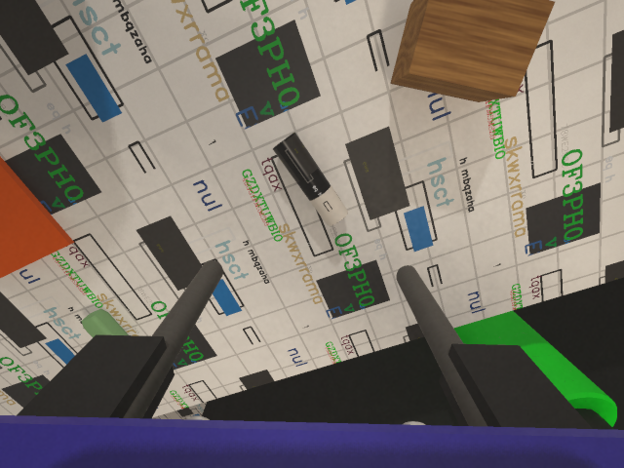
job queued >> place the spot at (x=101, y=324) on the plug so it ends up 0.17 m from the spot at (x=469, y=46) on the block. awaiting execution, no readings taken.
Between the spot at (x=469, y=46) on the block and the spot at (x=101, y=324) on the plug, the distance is 0.319 m.
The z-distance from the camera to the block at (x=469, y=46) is 0.131 m.
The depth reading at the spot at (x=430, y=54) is 0.132 m.
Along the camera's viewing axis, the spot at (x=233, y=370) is 0.258 m out.
